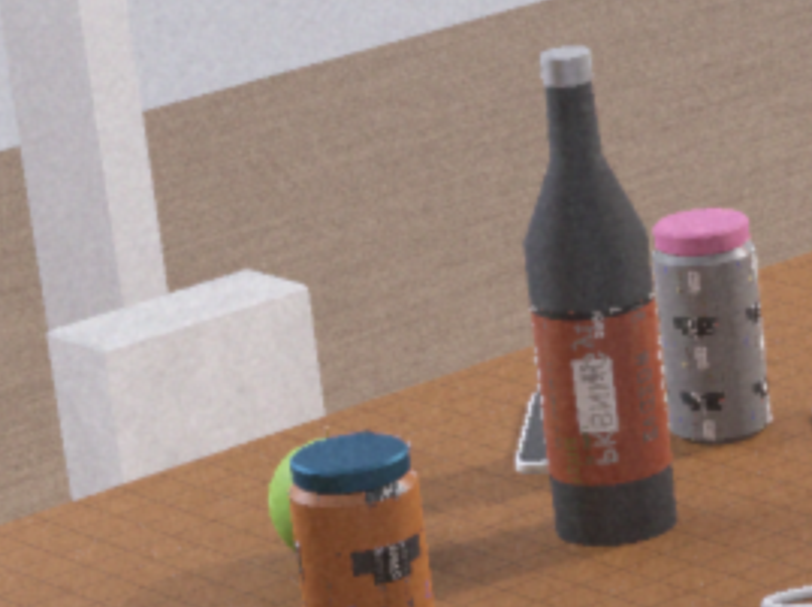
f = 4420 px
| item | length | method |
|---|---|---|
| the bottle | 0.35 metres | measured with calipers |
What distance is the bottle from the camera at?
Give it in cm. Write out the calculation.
True span = 35.0 cm (from the question)
Edges: (565, 50), (618, 545)
Apparent span = √((618 - 565)² + (545 - 50)²) = 498 px
Depth = focal length × true span / apparent span = 4420 × 35.0 / 498 = 310.6 cm
